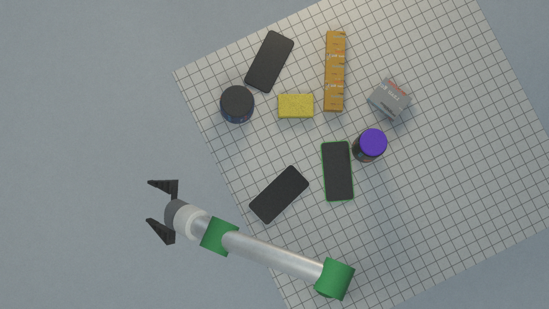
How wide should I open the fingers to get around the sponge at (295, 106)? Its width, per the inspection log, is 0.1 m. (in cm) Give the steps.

Physical size ≈ 10.0 cm (given)
There's nothing to calculate: the width is 10.0 cm.
